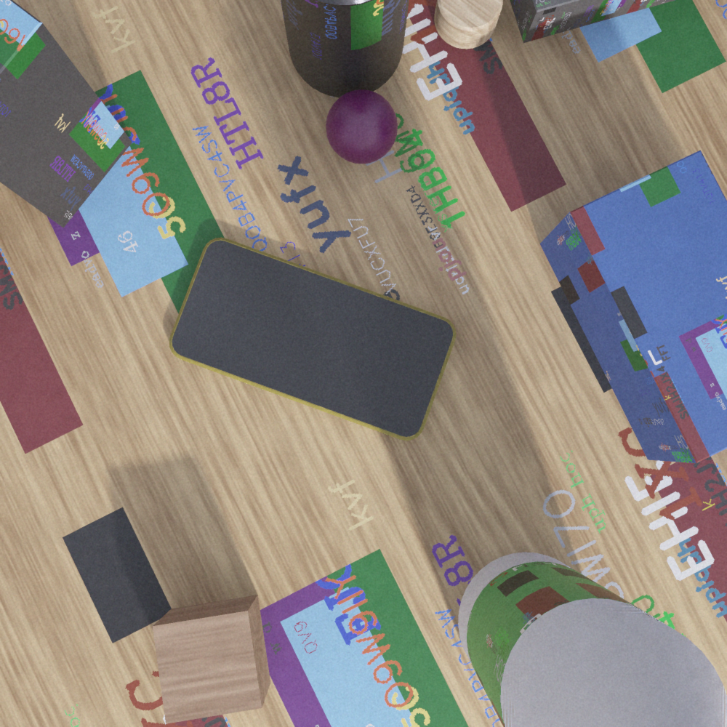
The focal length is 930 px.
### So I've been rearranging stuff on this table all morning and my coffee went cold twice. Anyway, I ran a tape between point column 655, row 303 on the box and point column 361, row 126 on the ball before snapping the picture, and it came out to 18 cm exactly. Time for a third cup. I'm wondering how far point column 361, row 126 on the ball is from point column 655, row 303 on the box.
18 cm.

